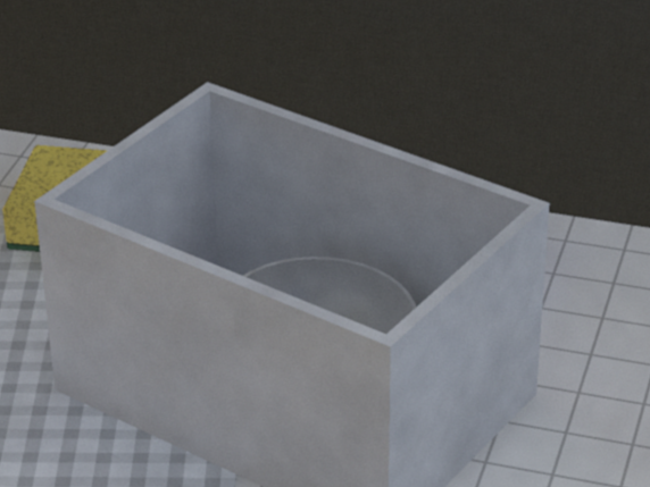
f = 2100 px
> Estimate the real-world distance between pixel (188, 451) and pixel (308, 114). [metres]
Looks like 0.68 metres.
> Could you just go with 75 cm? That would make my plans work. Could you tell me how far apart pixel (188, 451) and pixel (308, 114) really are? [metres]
Estimated: 0.68 metres.
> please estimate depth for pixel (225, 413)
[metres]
Pixel (225, 413) sits about 1.46 metres away.
